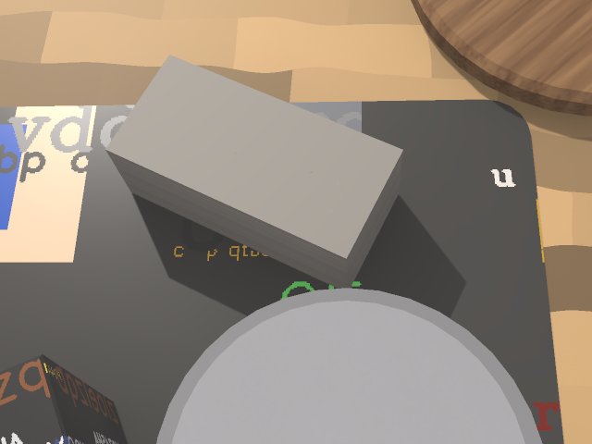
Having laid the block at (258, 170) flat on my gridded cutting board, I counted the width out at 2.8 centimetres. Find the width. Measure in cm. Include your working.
True size = 2.8 cm, as given
Answer: 2.8 cm
